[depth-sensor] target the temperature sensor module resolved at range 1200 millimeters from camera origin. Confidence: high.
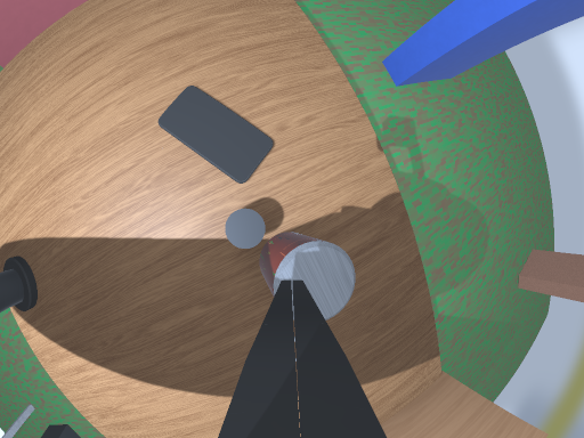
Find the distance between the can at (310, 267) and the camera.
roughly 183 millimeters
